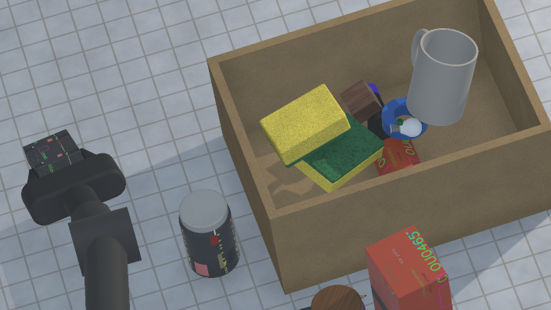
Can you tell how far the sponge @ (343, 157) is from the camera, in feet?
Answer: 16.5
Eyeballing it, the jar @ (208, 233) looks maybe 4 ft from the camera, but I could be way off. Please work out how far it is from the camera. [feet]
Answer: 16.3
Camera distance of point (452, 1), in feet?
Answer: 16.8
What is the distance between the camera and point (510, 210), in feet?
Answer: 16.5
